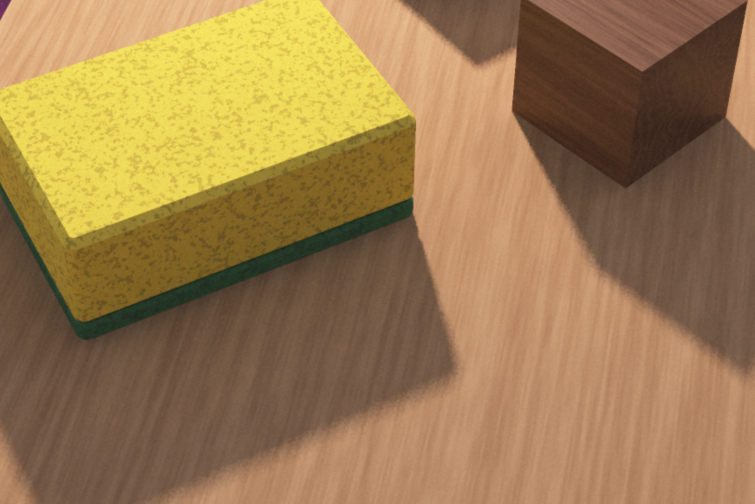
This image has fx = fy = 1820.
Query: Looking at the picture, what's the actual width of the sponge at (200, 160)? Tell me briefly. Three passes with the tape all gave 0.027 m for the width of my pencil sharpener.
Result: The physical width of the sponge at (200, 160) comes out to 0.069 m.
